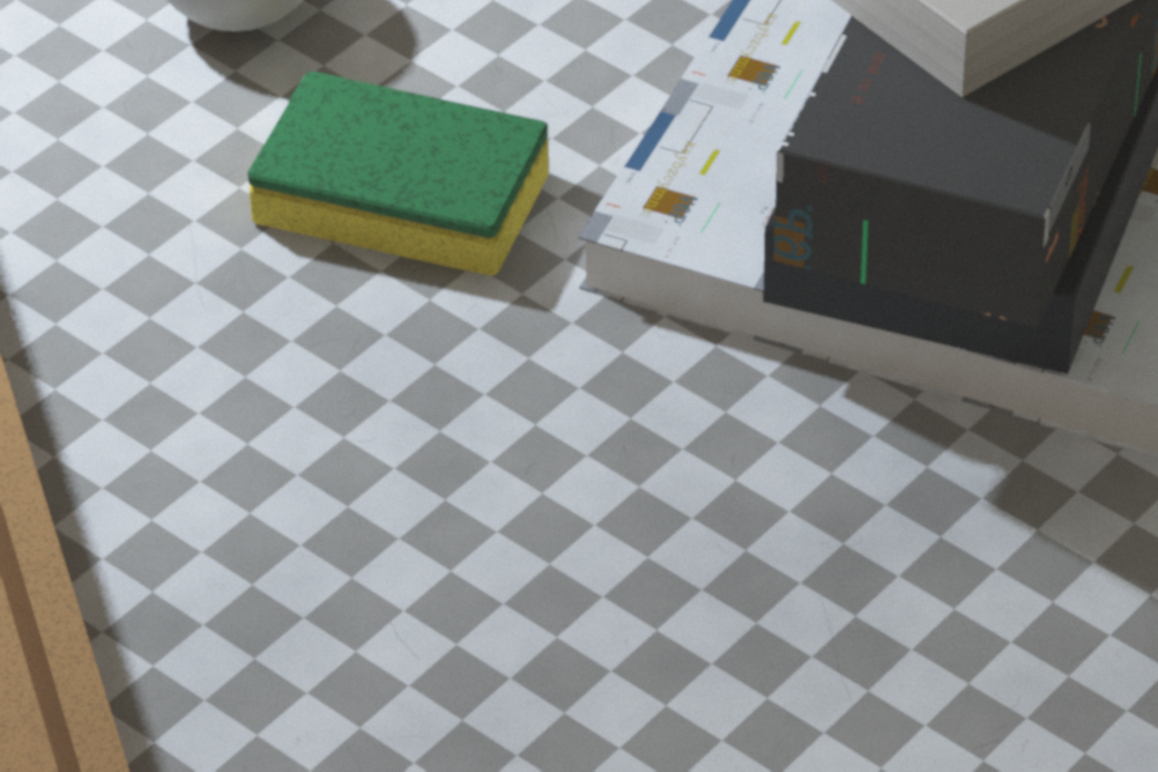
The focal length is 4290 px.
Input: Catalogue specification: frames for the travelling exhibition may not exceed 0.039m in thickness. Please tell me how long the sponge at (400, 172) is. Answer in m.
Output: Along its longest axis, the sponge at (400, 172) measures 0.1m.
